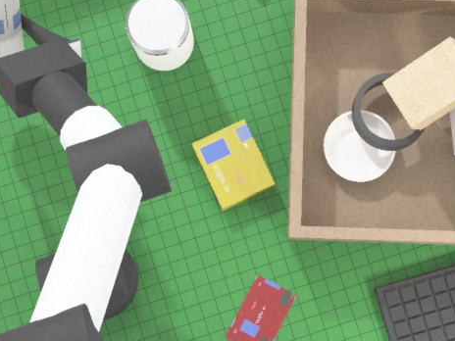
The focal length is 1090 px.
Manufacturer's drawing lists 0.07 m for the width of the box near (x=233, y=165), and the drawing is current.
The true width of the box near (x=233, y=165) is 0.07 m.
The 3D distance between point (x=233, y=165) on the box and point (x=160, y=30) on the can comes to 0.19 m.
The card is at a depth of 1.31 m.
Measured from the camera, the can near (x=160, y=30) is 1.25 m away.
